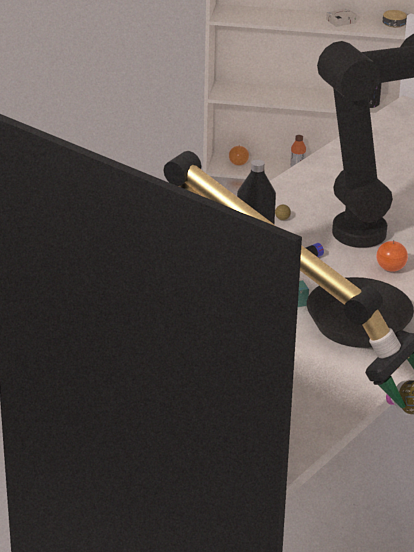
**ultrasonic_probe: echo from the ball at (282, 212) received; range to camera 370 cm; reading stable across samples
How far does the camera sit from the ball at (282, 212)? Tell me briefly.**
No need to estimate: it's 370 cm.

